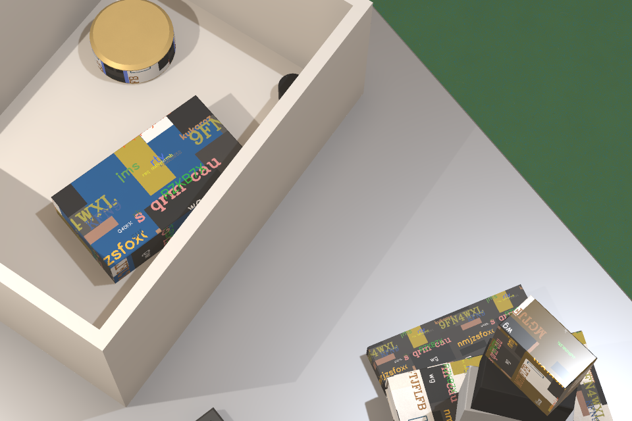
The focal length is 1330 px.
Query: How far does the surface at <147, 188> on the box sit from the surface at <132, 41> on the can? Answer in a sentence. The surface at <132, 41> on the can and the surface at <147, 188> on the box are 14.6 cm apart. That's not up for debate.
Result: I'll go with the given 14.6 cm.
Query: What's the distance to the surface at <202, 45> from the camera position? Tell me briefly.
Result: 120.5 cm.
